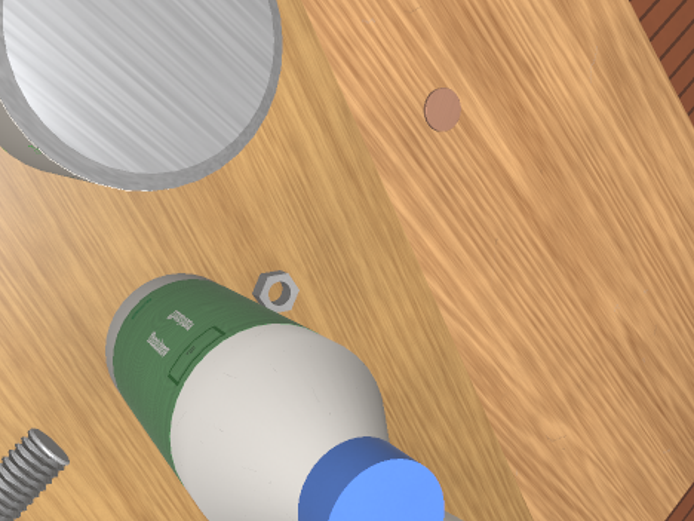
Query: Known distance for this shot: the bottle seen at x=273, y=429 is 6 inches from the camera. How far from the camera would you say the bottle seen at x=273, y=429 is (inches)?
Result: 6 inches
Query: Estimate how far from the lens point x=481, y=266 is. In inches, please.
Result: around 13 inches
